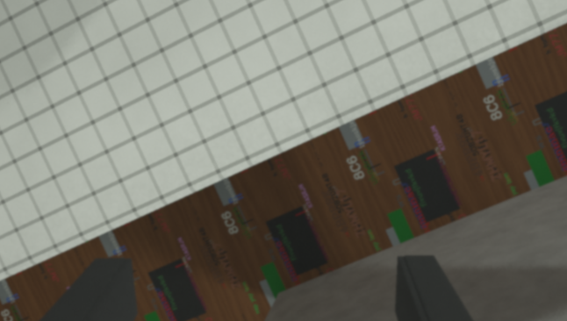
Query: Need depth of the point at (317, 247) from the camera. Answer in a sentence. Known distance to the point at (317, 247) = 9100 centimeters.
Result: That 9100 centimeters doesn't fit this picture. I'd estimate 123.7 centimeters.
